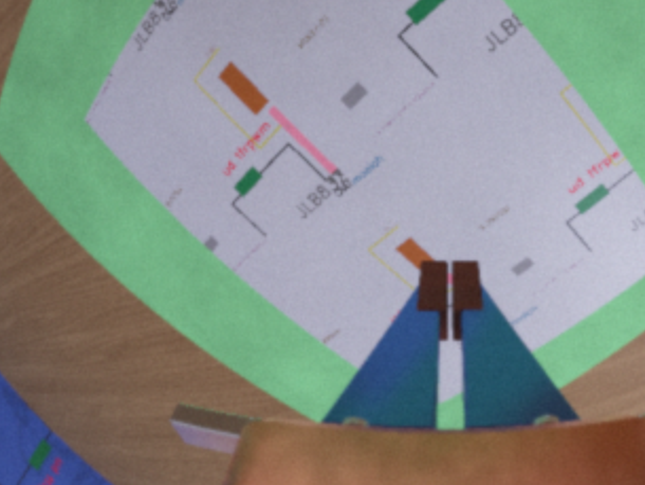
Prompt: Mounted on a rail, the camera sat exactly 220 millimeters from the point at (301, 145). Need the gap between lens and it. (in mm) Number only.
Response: 220

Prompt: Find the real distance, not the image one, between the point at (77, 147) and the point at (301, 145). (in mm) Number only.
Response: 160

